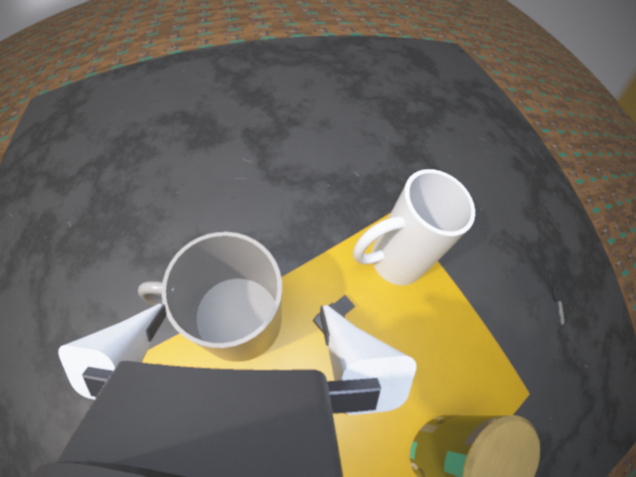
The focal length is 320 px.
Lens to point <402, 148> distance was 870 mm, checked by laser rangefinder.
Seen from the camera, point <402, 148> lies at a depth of 870 mm.
